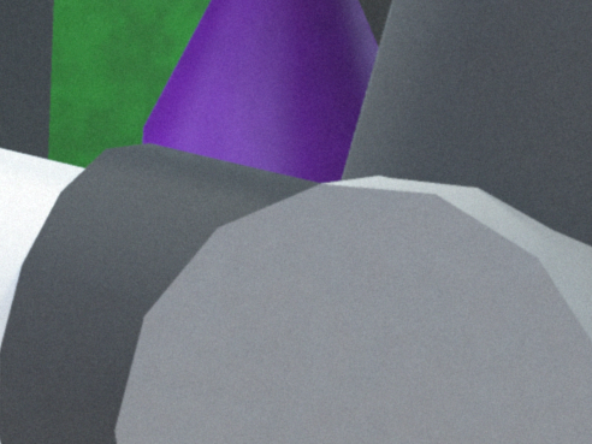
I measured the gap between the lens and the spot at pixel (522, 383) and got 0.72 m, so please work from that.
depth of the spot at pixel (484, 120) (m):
0.74
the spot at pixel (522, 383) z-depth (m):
0.72
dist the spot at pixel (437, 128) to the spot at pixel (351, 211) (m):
0.02
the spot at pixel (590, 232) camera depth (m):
0.74
